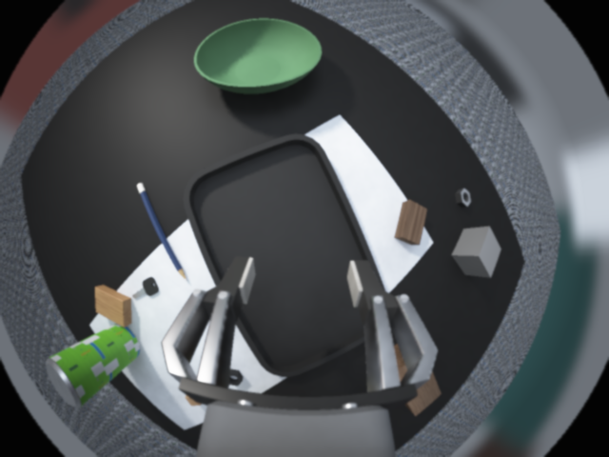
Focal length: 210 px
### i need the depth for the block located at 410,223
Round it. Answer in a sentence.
It's 0.22 m away.

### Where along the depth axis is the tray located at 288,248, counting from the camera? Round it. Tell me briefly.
Maybe 0.21 m.

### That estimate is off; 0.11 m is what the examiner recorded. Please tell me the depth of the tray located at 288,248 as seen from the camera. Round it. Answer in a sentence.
That's given as 0.11 m.

